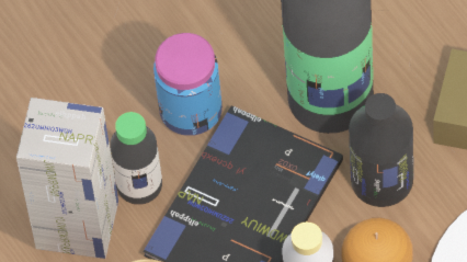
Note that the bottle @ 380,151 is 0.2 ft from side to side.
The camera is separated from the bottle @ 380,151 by 11.7 ft.
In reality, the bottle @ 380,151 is 0.2 ft wide.
